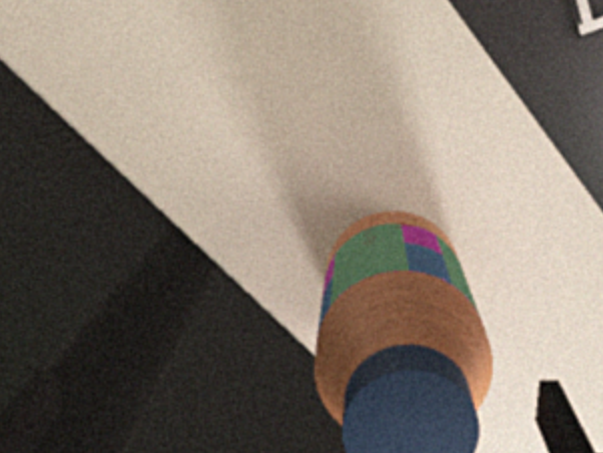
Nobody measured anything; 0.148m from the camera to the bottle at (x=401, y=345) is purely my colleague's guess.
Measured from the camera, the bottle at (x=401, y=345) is 0.178m away.
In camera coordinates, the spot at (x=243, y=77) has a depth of 0.251m.
